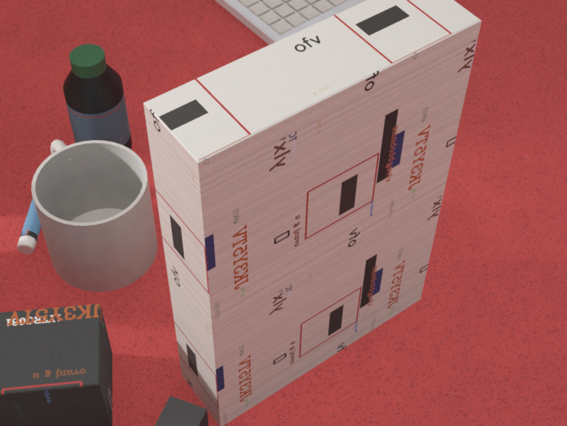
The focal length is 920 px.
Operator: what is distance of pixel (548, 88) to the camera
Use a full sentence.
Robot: Seen from the camera, pixel (548, 88) lies at a depth of 93 cm.
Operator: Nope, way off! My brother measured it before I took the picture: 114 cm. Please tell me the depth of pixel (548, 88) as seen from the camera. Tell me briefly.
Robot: The camera sees pixel (548, 88) at a depth of 114 cm.
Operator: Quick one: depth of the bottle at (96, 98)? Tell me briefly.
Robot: The scene depth at the bottle at (96, 98) is 97.4 cm.
